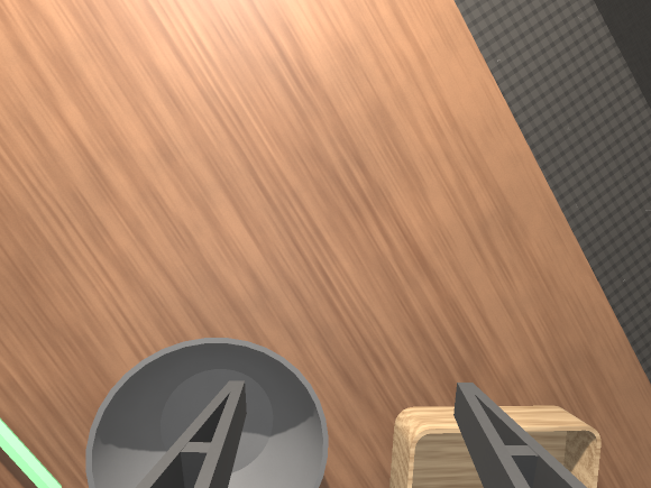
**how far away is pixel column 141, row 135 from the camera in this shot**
Around 23.6 centimetres.

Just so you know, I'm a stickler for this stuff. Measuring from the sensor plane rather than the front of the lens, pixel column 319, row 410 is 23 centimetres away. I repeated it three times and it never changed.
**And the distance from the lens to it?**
23 centimetres.

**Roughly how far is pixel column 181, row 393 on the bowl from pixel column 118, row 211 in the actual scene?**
Around 11.7 centimetres.

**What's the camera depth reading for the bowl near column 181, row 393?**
Around 24.8 centimetres.

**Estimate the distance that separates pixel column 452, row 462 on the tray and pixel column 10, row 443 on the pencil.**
Around 27.7 centimetres.

